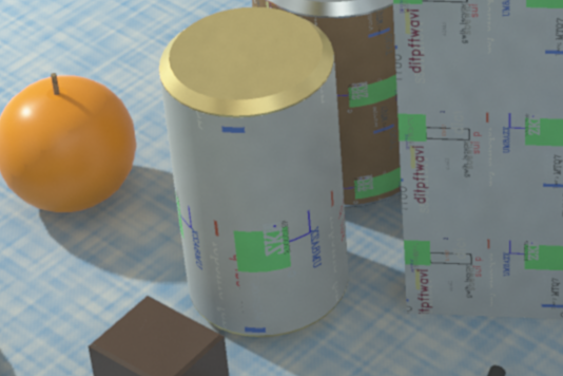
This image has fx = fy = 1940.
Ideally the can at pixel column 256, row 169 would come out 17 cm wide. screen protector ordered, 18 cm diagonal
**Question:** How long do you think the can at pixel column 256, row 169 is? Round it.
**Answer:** 13 cm

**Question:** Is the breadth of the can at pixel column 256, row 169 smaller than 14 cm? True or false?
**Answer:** true

